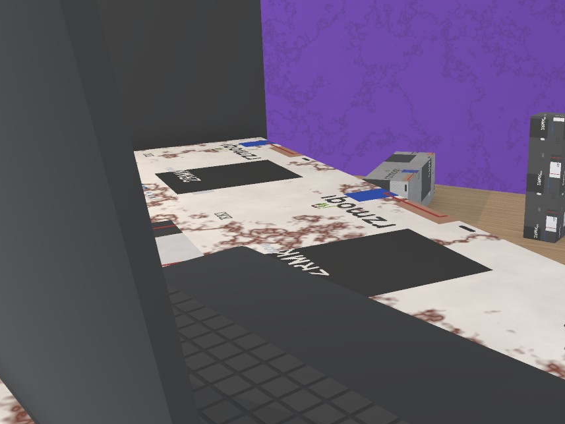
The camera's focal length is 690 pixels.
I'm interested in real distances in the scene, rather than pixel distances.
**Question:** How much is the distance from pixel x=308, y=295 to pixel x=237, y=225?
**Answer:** Around 232 millimetres, point to point.

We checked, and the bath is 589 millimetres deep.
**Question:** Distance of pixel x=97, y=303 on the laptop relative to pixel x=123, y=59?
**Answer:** Just about 958 millimetres.

